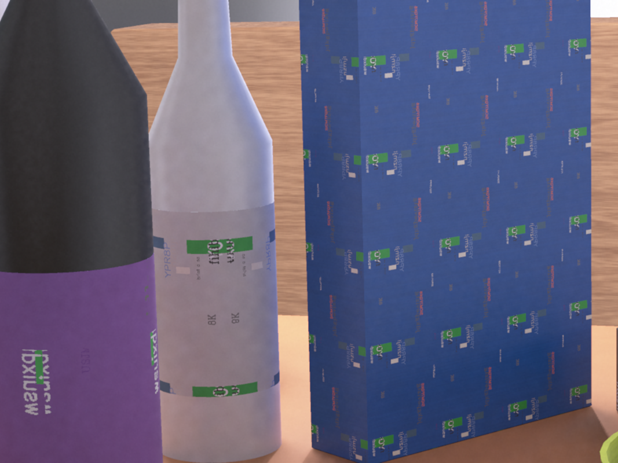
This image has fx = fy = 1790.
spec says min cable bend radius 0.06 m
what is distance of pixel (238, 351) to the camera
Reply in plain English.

Looks like 1.05 m.

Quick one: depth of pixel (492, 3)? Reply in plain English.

Approximately 1.06 m.

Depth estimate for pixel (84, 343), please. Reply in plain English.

About 0.84 m.

